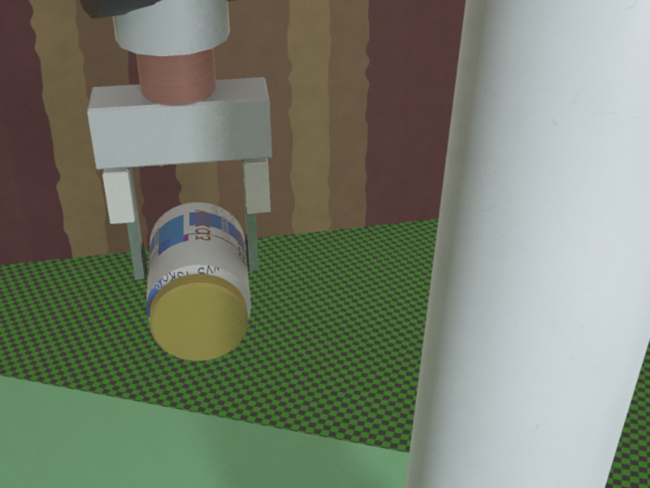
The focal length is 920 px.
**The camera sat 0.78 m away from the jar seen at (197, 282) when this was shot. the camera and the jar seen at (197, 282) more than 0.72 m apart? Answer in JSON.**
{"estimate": true}

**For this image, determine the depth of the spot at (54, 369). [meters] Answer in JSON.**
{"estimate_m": 2.654}

